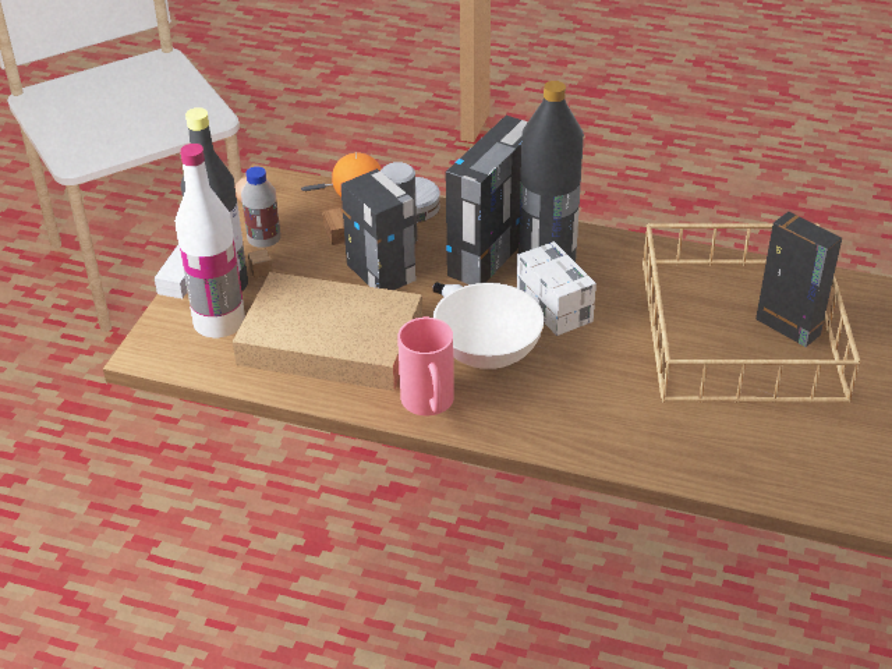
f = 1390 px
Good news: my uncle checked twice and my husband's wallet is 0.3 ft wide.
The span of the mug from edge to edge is 0.2 ft.
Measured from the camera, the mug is 6 ft away.
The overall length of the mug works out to 0.4 ft.
